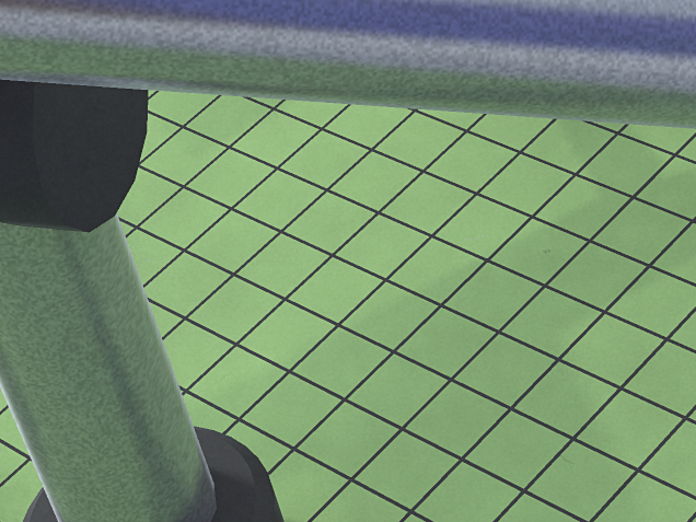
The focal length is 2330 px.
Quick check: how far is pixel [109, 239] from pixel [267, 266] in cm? Taking depth into account, pixel [109, 239] and pixel [267, 266] are 18.6 centimeters apart.
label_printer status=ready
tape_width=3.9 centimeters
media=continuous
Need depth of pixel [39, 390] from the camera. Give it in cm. Pixel [39, 390] sits 53.9 centimeters from the camera.
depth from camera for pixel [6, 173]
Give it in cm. The range from the camera to pixel [6, 173] is 48 centimeters.
